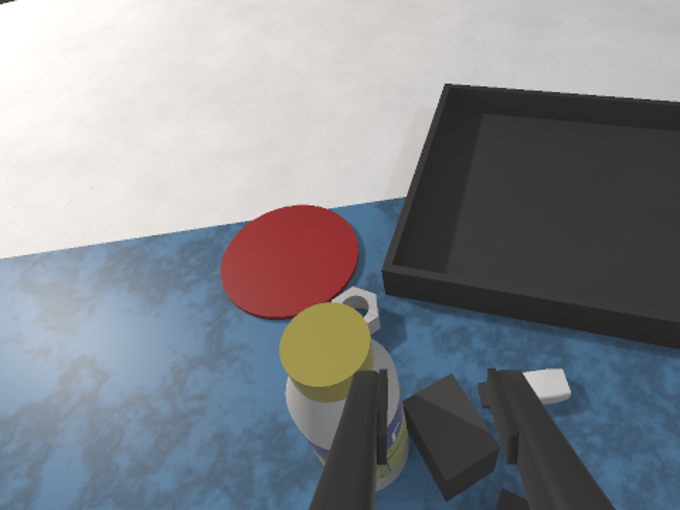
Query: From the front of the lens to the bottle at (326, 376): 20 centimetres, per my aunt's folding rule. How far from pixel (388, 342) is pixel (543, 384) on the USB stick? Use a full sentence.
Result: The 3D distance between pixel (543, 384) on the USB stick and pixel (388, 342) comes to 10.8 centimetres.
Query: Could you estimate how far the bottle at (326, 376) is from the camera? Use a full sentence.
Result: Relative to the camera, the bottle at (326, 376) sits at a depth of 20 centimetres.
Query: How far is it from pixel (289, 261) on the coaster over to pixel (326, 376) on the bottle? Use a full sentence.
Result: The vector from pixel (289, 261) on the coaster to pixel (326, 376) on the bottle has a length of 21.8 centimetres.
